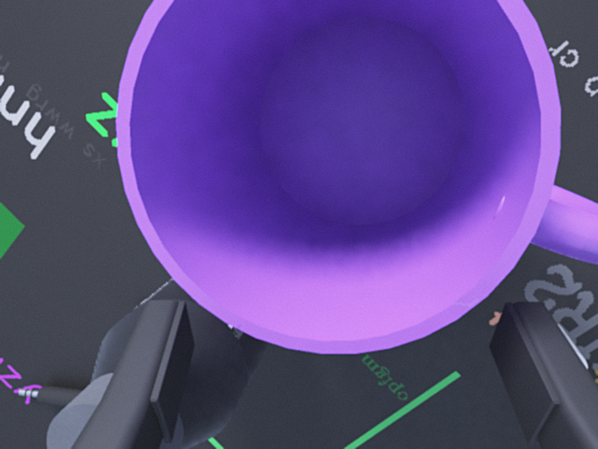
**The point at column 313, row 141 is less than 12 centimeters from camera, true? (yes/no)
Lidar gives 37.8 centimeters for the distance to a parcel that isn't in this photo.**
no

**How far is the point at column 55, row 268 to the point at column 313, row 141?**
It comes to 14.5 centimeters.

